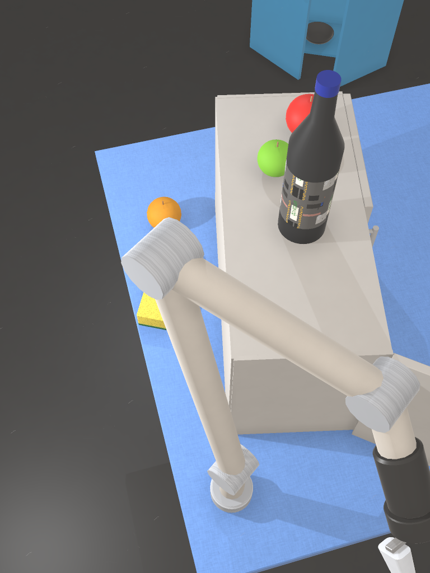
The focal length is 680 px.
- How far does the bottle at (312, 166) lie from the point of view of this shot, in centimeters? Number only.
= 90.8
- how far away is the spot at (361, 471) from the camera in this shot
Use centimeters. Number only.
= 120.9
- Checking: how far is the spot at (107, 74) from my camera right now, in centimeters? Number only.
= 290.4
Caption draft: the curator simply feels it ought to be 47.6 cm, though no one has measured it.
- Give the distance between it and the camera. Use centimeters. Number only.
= 290.4
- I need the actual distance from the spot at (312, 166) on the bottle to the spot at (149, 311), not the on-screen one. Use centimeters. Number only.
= 53.5
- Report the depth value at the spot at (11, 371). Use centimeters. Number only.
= 220.2
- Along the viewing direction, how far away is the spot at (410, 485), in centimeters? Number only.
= 74.6
